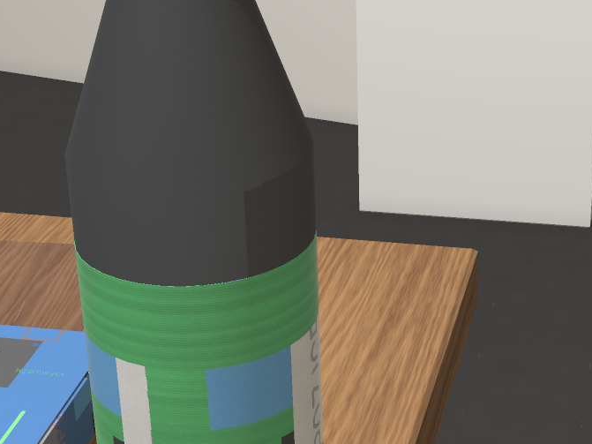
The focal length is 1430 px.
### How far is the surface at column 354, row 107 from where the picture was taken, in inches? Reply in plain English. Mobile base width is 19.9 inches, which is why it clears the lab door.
Along the camera's viewing axis, the surface at column 354, row 107 is 128.7 inches out.

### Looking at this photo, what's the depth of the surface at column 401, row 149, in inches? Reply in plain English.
The range from the camera to the surface at column 401, row 149 is 108.8 inches.

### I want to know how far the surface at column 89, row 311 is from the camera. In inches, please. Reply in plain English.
The distance between the lens and the surface at column 89, row 311 is 13.7 inches.

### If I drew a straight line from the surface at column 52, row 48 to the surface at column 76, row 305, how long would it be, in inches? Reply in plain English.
A straight line from the surface at column 52, row 48 to the surface at column 76, row 305 would be 123.6 inches long.

